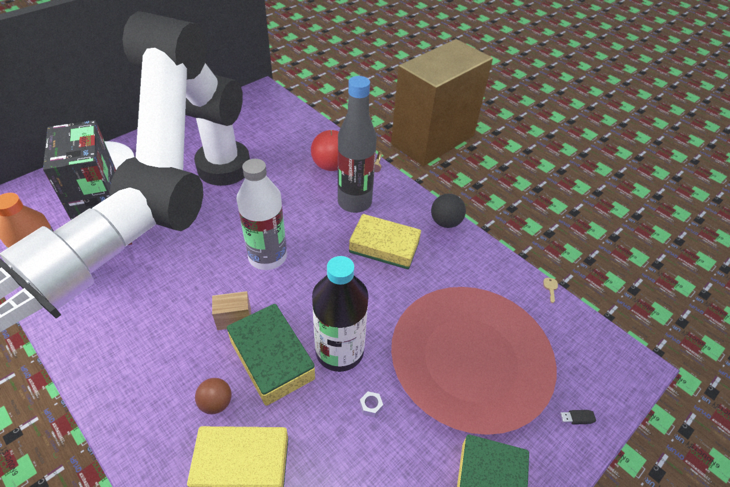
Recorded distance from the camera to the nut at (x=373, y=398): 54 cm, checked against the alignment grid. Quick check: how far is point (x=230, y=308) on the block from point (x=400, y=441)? about 23 cm
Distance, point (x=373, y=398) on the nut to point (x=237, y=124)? about 51.9 cm
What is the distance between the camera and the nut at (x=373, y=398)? 54 cm
